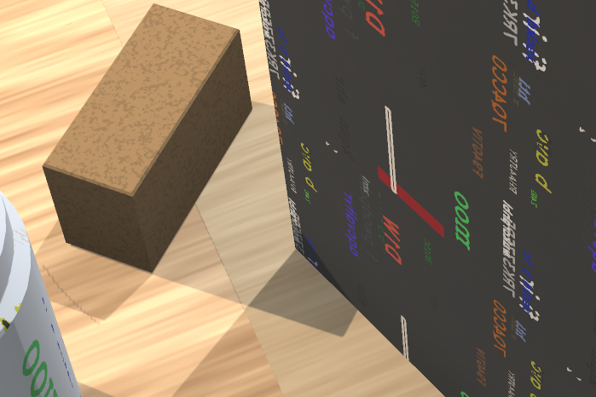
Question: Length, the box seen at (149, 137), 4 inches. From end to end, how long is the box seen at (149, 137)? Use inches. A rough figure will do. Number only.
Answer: 4

